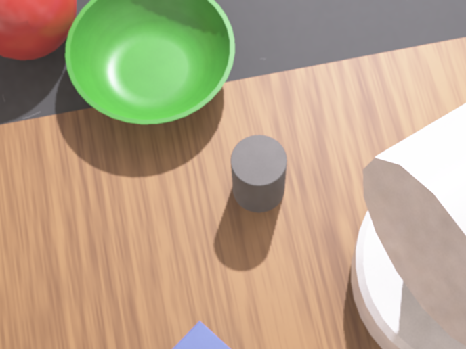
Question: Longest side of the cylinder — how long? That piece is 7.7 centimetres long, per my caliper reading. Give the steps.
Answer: True size = 7.7 cm (as stated)
No estimate is needed, so the answer is 7.7 cm.
